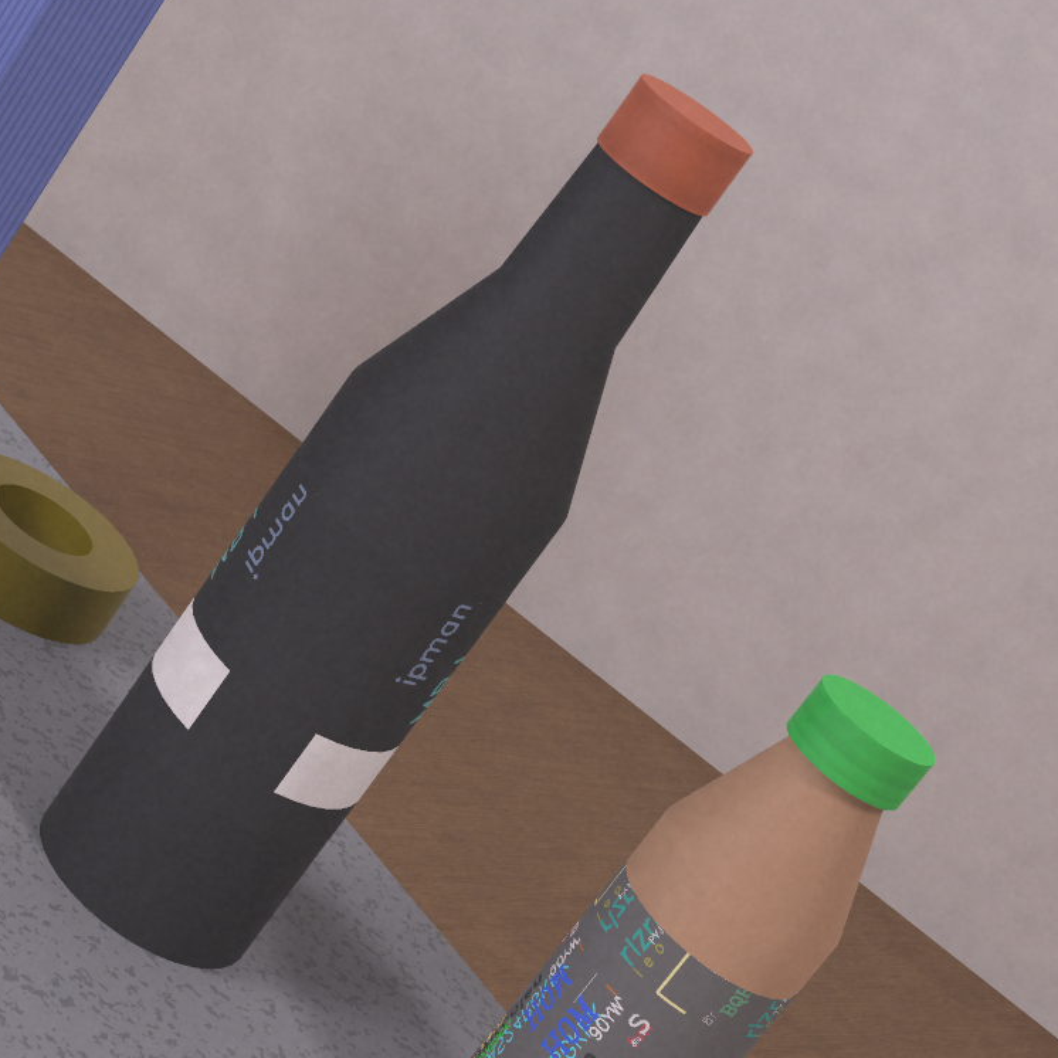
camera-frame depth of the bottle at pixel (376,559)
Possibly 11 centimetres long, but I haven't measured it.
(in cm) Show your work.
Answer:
True size ≈ 23.4 cm
Edges: (106, 925), (706, 109)
Size in pixels = √((706 − 106)² + (925 − 109)²) = 1013 px
Focal length ≈ 2940 px
Distance from the camera = focal length × true size / size in pixels = 2940 × 23.4 / 1013 = 67.9 cm
